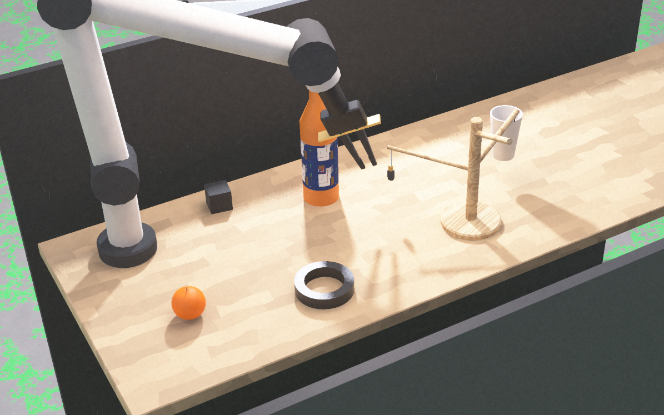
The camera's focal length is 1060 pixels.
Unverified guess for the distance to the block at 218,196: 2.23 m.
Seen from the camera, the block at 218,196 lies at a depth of 2.2 m.
